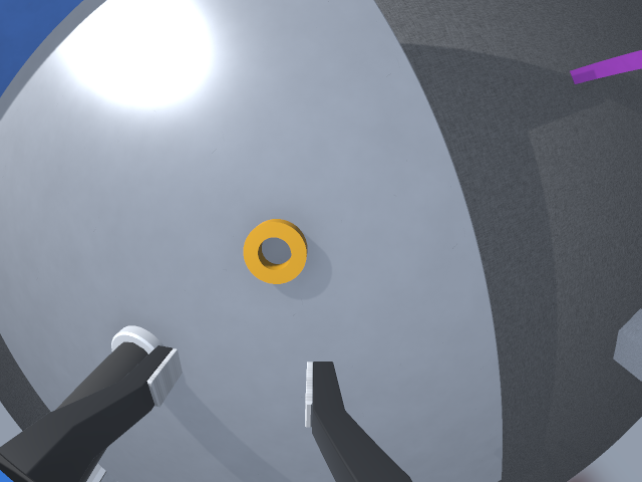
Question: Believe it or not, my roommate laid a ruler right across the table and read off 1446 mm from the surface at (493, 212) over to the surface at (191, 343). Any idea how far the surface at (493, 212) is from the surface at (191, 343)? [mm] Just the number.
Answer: 1446

